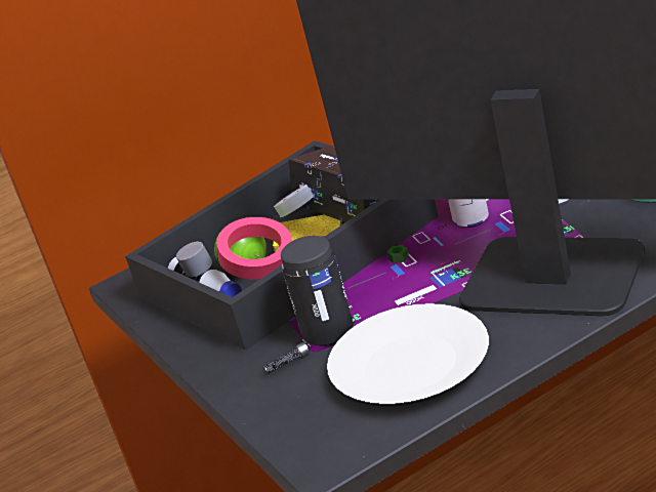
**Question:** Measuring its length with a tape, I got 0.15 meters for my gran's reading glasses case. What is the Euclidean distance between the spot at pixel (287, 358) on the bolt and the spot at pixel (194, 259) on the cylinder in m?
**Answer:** 0.24 meters.

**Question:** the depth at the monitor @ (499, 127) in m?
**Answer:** 1.61 meters.

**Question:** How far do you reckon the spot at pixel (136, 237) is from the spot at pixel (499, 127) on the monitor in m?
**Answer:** 0.84 meters.

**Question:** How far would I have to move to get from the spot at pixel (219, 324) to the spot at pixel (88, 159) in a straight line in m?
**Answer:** 0.51 meters.

